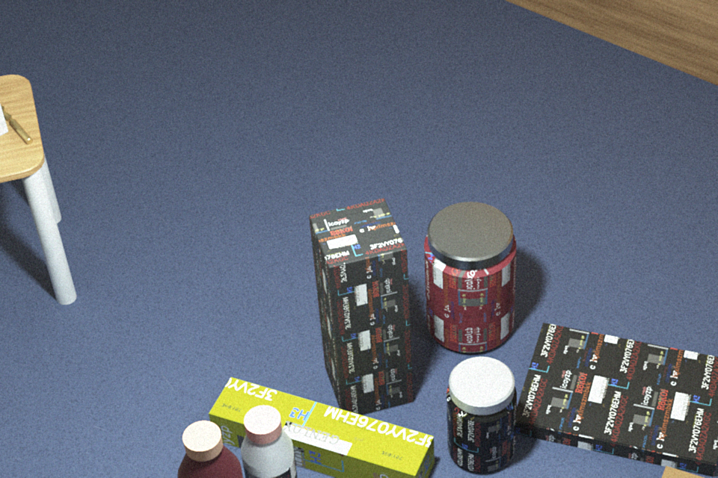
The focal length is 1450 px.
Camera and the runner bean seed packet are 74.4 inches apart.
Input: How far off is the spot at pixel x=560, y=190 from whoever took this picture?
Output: The spot at pixel x=560, y=190 sits about 61 inches away.
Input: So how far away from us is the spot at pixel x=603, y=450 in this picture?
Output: 51 inches.
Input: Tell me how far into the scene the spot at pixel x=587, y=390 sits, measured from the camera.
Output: Looks like 52.2 inches.
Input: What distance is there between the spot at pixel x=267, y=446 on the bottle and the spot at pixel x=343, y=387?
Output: Around 5.5 inches, point to point.
